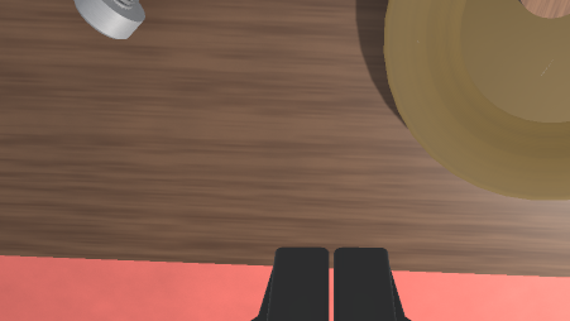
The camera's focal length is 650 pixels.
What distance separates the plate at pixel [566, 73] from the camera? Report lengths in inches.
15.9

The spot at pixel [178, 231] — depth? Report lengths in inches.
19.1

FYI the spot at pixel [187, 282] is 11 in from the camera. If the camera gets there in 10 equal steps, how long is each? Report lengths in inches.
1.1

